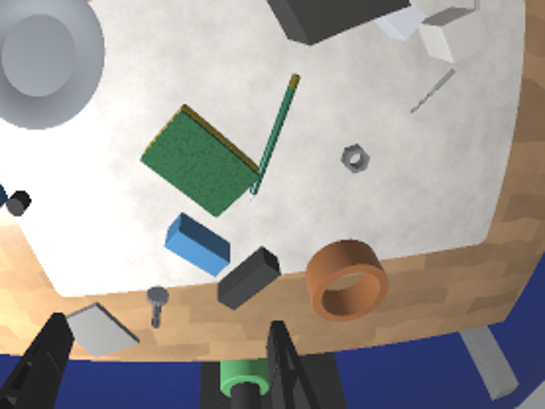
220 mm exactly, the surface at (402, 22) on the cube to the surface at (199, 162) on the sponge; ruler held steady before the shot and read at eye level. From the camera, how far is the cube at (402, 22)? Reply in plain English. The cube at (402, 22) has a depth from the camera of 255 mm.
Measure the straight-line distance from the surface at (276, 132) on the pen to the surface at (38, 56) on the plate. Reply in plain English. As the crow flies, the surface at (276, 132) on the pen to the surface at (38, 56) on the plate is 239 mm.
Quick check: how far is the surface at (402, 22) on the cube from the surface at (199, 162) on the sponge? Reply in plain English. The vector from the surface at (402, 22) on the cube to the surface at (199, 162) on the sponge has a length of 220 mm.
